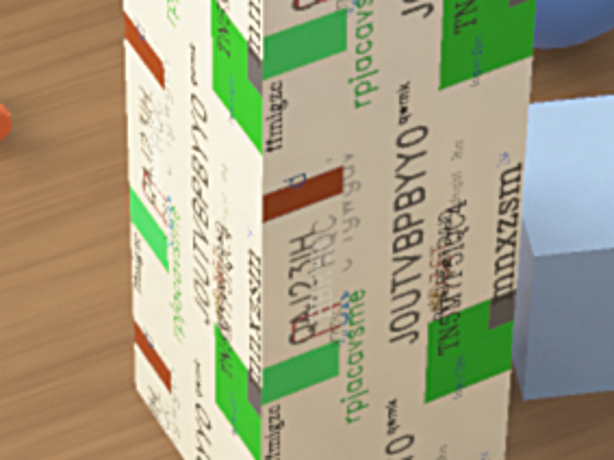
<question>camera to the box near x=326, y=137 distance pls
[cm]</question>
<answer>About 87.2 cm.</answer>
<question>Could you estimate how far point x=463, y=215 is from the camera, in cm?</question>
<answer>About 91.3 cm.</answer>
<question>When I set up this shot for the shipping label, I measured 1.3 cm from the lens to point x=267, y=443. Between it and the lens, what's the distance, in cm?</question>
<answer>1.3 cm can't be right. It looks like about 93.4 cm.</answer>
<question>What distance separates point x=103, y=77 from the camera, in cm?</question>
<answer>About 108.8 cm.</answer>
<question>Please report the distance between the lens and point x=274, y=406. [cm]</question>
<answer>About 92.6 cm.</answer>
